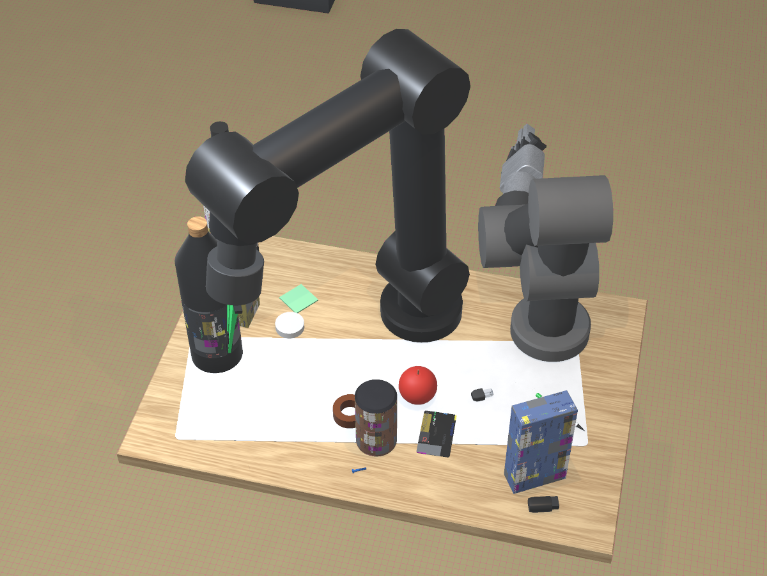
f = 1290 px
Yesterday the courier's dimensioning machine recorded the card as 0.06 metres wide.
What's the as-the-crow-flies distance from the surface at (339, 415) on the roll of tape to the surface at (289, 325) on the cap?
0.25 metres
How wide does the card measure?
0.06 metres
